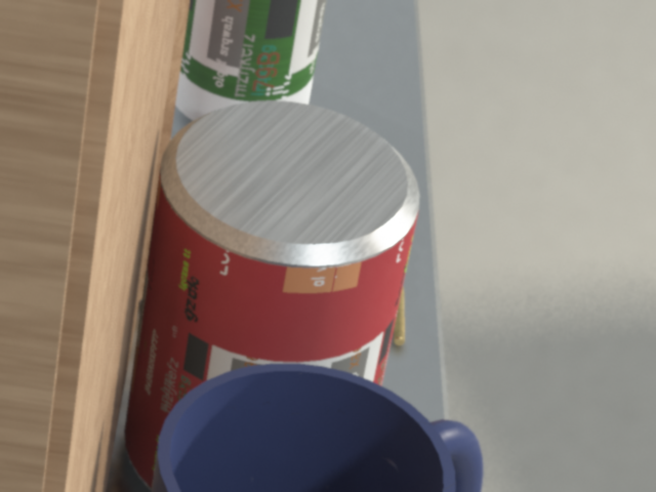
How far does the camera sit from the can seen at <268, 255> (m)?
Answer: That's 0.759 m.
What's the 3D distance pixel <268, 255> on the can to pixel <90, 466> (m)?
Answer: About 0.123 m, straight-line.
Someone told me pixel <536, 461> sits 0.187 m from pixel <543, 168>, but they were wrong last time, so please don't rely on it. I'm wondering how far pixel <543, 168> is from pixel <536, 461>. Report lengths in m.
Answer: They're about 0.379 m apart.
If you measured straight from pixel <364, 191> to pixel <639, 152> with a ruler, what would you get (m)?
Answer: I get 1.717 m.
